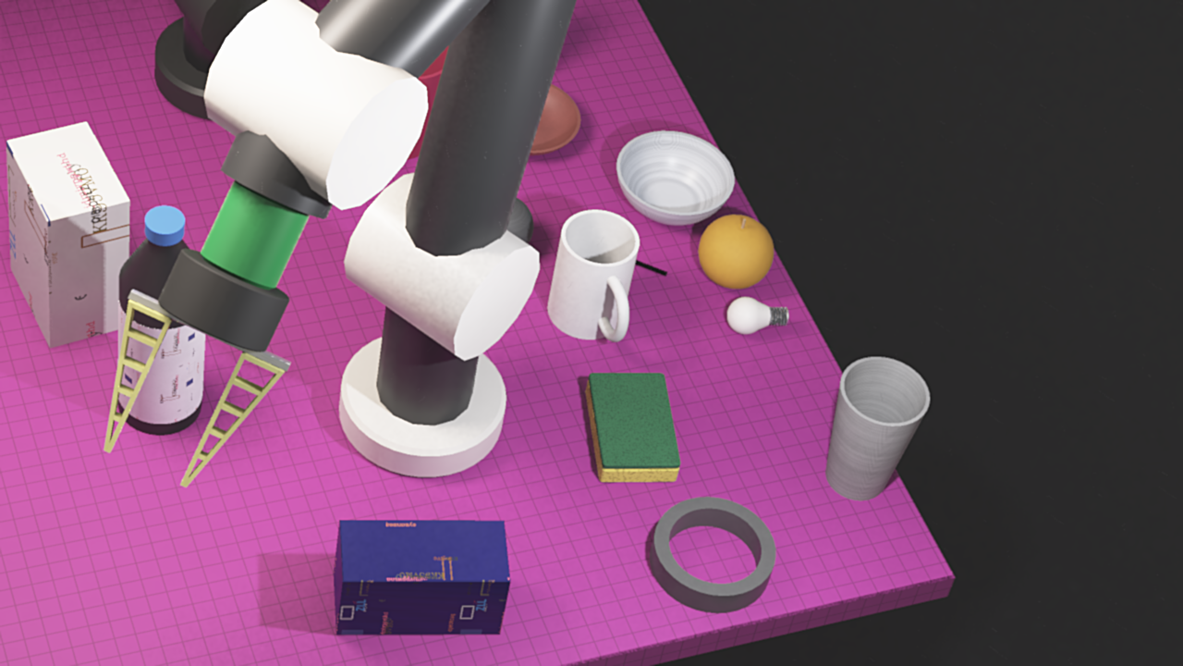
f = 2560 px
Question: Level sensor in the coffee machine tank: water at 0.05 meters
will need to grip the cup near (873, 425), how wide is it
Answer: 0.06 meters

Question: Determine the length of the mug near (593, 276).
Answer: 0.11 meters

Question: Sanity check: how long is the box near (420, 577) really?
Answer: 0.13 meters

